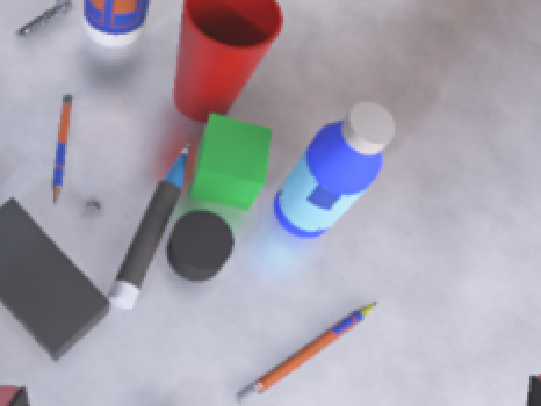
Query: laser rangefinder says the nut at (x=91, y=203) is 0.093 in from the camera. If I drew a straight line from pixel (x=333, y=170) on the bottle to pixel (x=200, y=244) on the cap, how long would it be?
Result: 4.1 in.
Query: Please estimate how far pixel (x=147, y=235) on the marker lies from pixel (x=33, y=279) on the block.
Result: 3.3 in.
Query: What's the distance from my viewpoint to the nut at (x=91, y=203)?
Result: Roughly 18 in. The 0.093 in figure must have the wrong number or unit.
